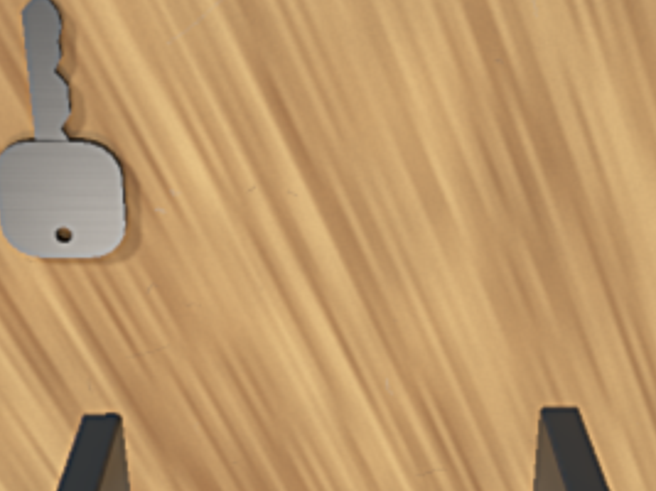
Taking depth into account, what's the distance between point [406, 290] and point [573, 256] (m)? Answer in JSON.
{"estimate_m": 0.04}
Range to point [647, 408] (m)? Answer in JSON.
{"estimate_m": 0.265}
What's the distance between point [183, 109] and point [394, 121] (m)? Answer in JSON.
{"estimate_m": 0.046}
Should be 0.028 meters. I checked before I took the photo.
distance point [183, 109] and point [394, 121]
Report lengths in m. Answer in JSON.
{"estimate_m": 0.028}
